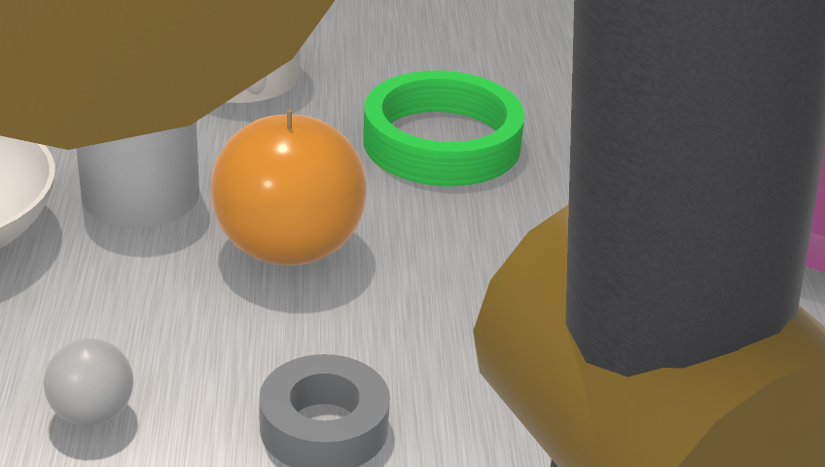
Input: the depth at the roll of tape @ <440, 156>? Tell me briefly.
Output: 80.8 centimeters, roughly.
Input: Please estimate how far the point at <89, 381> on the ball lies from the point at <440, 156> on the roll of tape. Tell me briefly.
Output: ~27.3 centimeters
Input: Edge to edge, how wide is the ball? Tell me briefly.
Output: 3.9 centimeters wide.
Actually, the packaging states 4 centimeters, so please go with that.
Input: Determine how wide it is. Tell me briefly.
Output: It's 4 centimeters, as stated.
